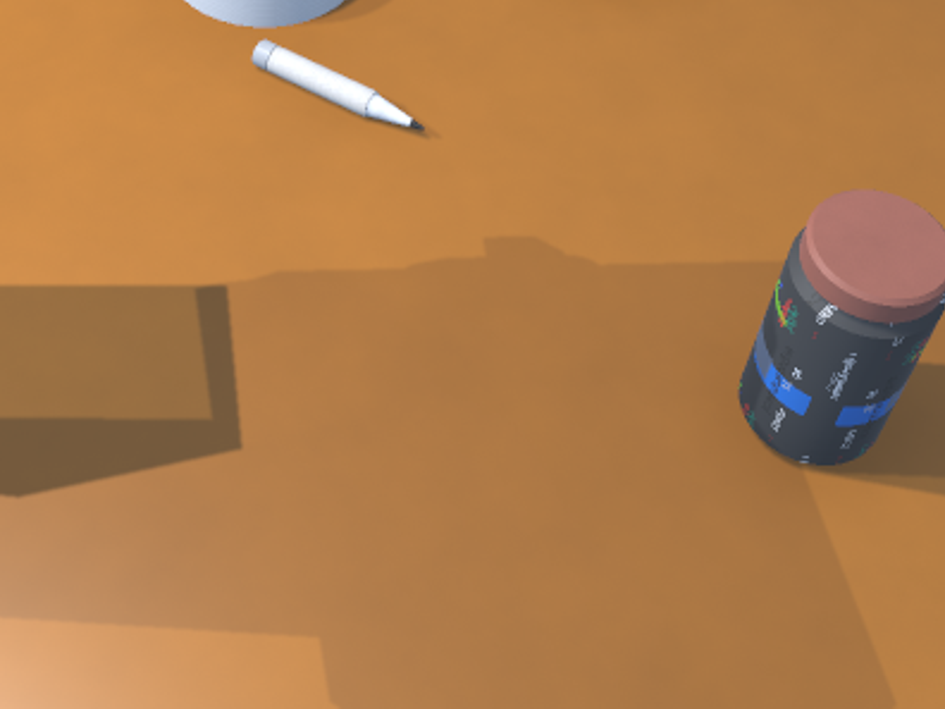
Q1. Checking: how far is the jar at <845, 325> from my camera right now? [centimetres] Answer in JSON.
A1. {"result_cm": 63.7}

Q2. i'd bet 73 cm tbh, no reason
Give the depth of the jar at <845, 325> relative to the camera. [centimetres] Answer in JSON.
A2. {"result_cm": 63.7}

